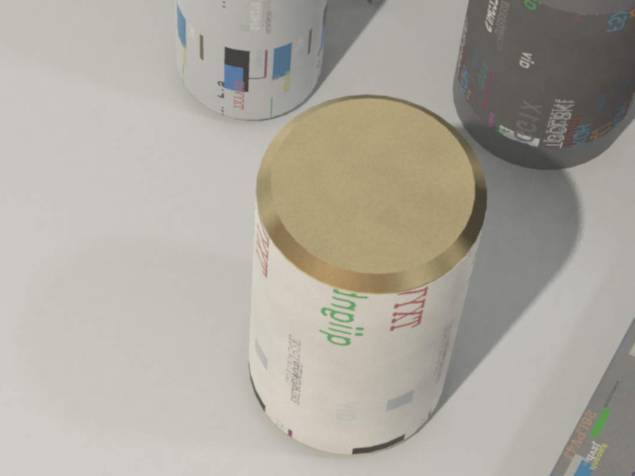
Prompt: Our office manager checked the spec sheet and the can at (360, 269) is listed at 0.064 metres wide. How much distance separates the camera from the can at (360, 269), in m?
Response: It's 0.536 metres away.

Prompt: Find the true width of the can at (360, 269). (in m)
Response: 0.064 metres wide.

